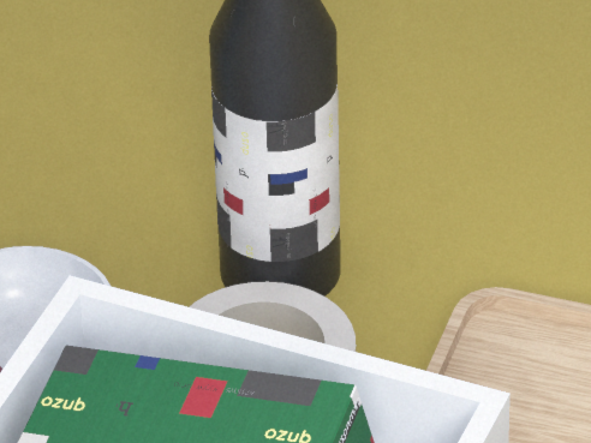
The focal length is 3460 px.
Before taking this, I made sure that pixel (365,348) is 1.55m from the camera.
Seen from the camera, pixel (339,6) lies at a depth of 1.75m.
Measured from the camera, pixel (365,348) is 1.55m away.
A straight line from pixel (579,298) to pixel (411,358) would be 0.09m long.
